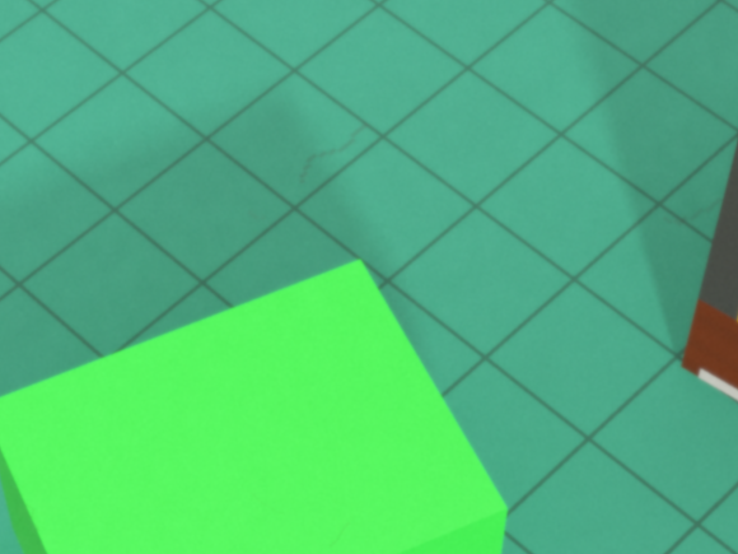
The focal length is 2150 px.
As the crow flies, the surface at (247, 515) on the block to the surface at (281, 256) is 5.8 cm.
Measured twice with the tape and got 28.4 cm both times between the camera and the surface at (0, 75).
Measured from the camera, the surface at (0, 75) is 28.4 cm away.
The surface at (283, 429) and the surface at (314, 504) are 0.9 cm apart.
